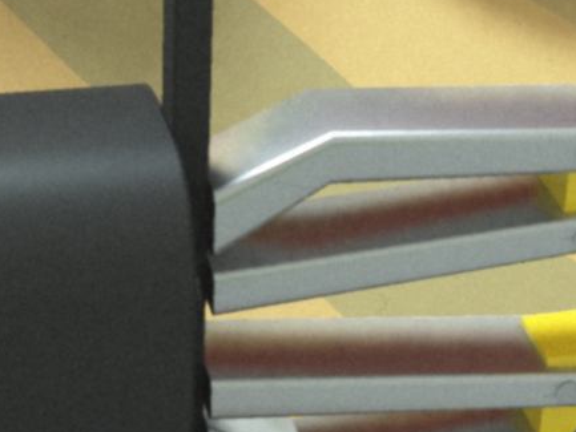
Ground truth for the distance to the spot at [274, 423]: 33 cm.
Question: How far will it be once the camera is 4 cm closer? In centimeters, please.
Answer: 29

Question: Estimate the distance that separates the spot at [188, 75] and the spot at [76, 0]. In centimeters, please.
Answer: 23.3

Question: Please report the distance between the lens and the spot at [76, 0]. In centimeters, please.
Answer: 52.1

